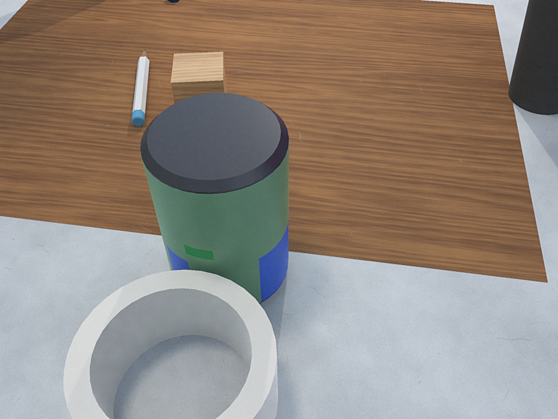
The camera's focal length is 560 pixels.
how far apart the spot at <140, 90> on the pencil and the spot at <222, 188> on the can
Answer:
249 mm
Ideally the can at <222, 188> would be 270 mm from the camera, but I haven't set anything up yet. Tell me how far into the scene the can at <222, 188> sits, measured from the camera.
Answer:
254 mm
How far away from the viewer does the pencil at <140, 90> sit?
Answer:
467 mm
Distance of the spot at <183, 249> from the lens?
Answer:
293 mm
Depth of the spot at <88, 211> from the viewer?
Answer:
389 mm
